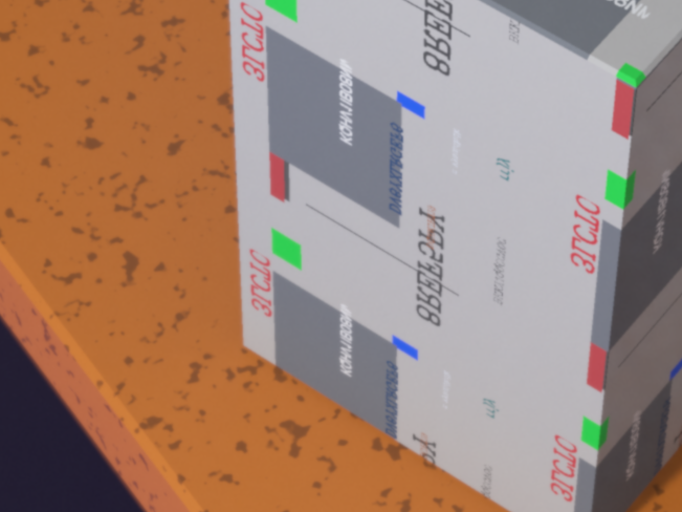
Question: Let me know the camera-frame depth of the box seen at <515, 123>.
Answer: 623 millimeters.

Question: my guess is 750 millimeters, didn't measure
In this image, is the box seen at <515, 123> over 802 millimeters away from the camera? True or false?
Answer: False.

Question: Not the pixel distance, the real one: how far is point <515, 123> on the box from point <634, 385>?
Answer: 82 millimeters.

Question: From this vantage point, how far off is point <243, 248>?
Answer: 720 millimeters.

